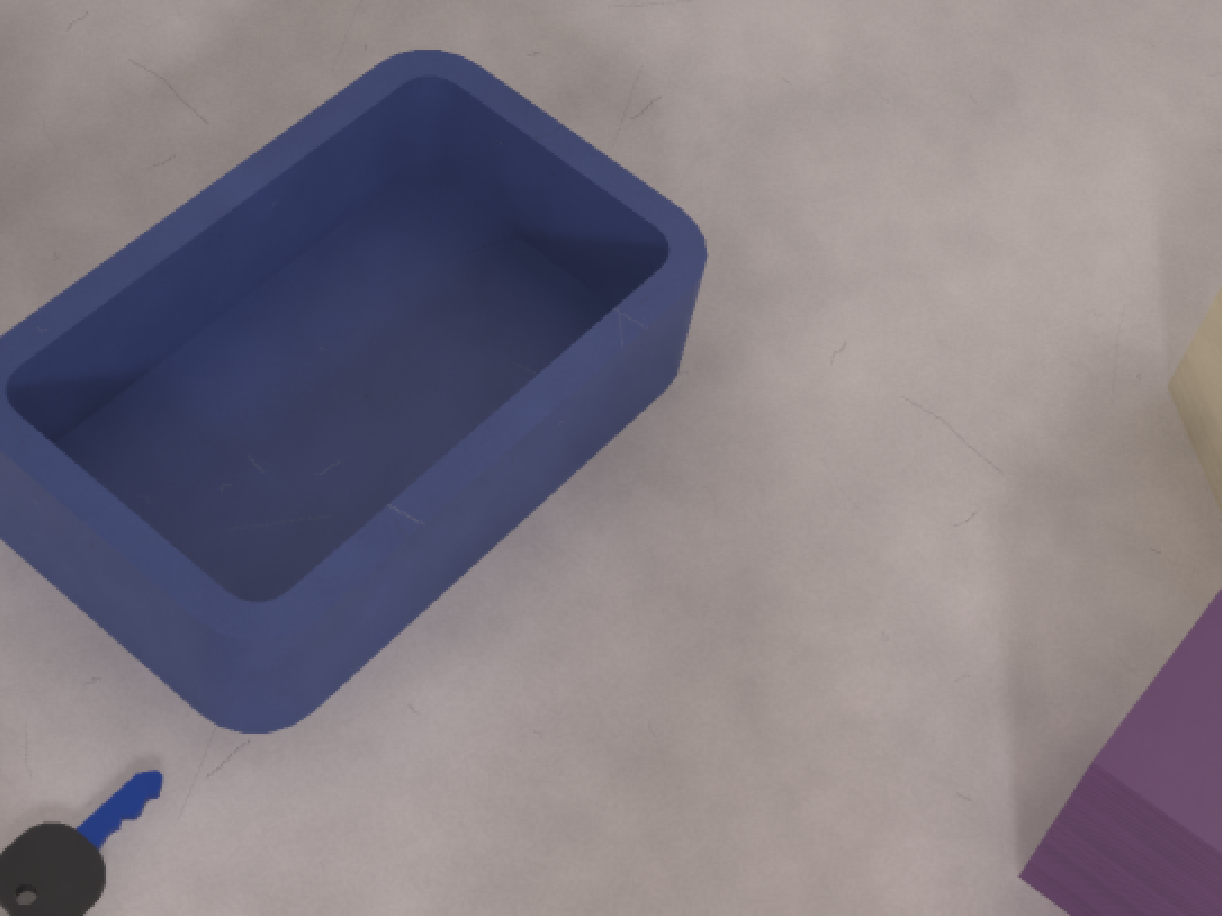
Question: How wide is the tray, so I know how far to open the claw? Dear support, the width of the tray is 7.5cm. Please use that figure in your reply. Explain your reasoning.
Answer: Physical size = 7.5 cm (given)
No estimate is needed, so the answer is 7.5 cm.
